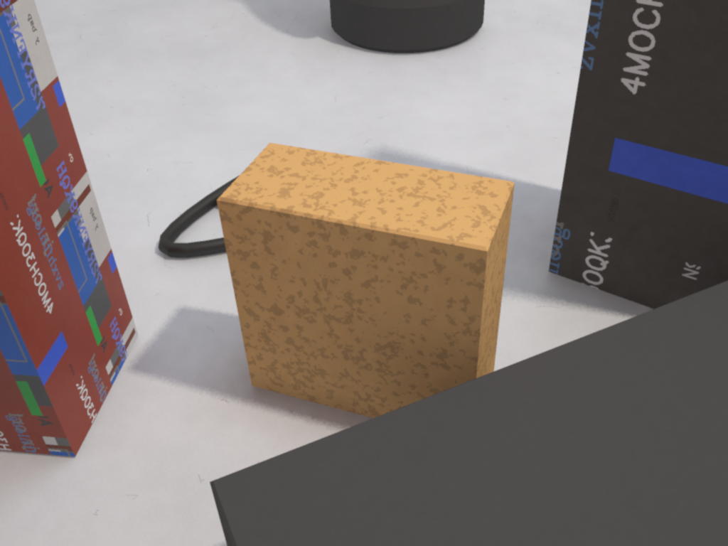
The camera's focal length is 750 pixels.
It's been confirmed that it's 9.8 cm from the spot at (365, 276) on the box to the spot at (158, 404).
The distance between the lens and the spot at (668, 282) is 28 cm.
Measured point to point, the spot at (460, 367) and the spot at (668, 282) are 10.6 cm apart.
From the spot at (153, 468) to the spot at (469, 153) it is 23 cm.
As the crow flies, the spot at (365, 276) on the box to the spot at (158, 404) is 9.8 cm.
